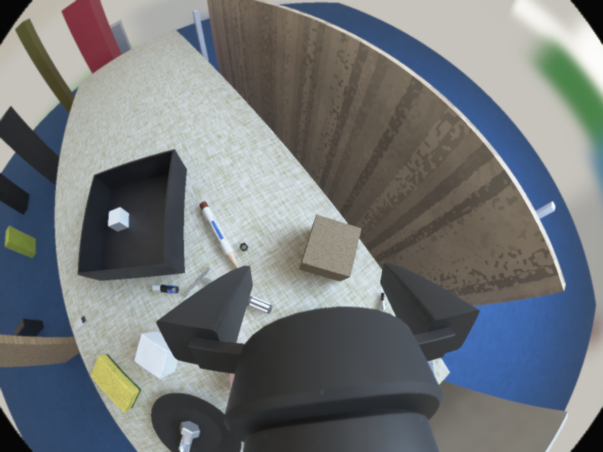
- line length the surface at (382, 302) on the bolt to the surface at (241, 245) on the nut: 0.258 m
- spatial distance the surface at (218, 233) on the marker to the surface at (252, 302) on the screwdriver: 0.129 m
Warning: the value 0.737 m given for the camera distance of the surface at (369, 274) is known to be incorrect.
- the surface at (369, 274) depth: 0.363 m
